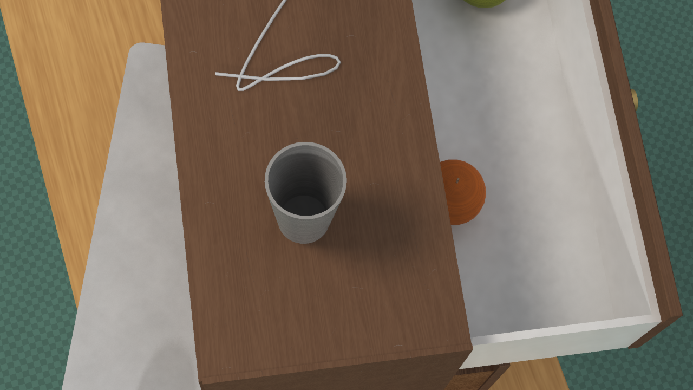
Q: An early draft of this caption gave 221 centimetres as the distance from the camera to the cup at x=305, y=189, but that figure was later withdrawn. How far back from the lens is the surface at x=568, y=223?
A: 132.2 centimetres
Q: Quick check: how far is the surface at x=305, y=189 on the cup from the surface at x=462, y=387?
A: 38 centimetres
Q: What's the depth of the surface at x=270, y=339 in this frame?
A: 110.6 centimetres
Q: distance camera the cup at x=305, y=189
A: 113.6 centimetres
